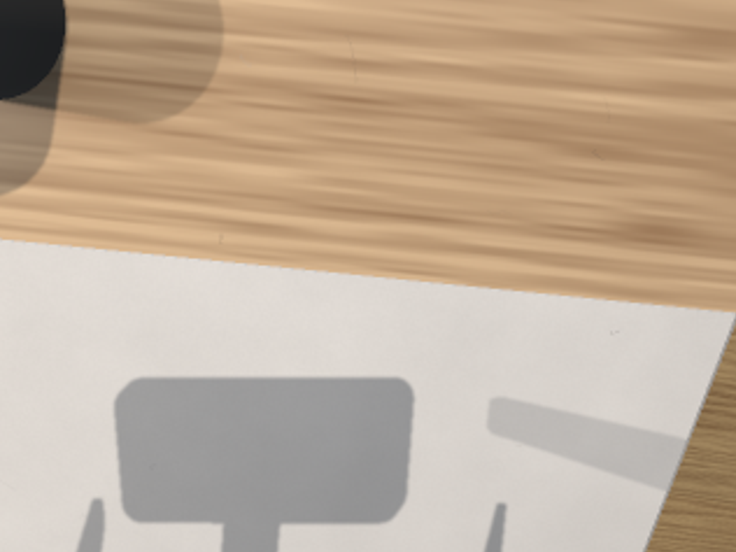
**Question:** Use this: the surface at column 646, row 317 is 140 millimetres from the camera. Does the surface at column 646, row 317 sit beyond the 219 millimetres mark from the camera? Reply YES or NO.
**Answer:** NO

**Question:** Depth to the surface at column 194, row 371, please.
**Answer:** about 141 millimetres

